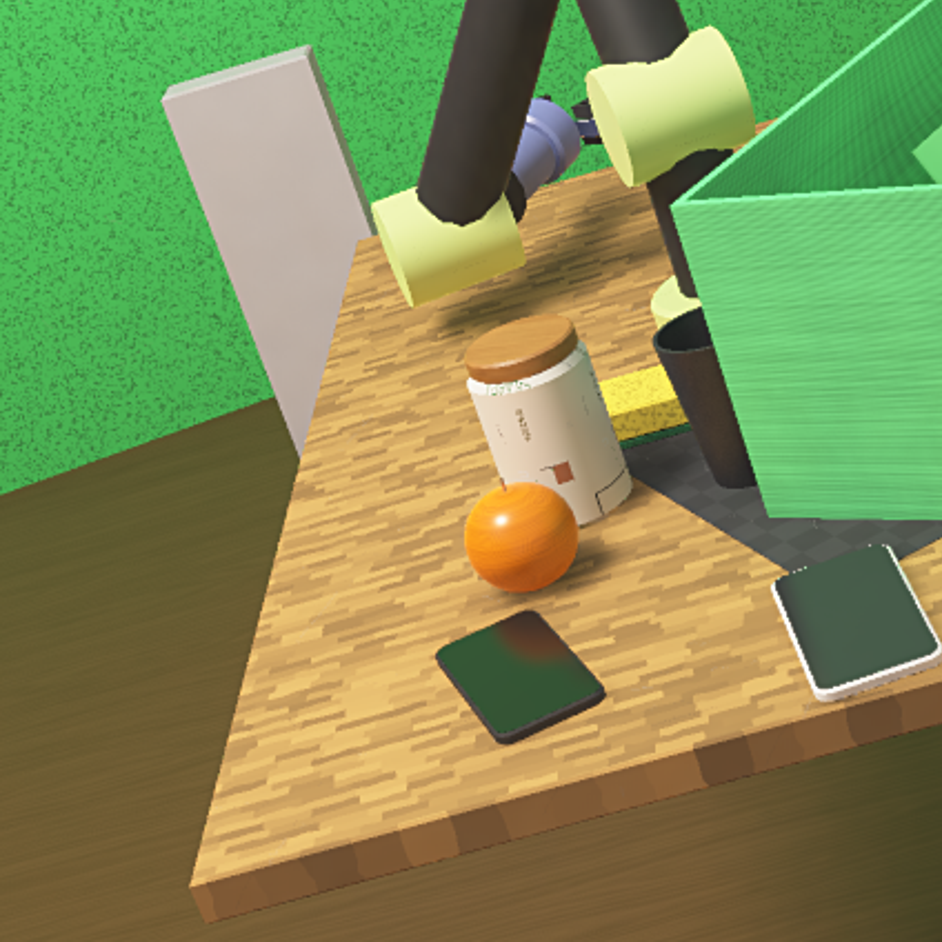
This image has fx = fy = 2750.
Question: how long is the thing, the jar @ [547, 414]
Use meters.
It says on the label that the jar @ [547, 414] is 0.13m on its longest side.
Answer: 0.13m.

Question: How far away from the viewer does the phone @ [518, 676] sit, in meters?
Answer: Around 1.47m.

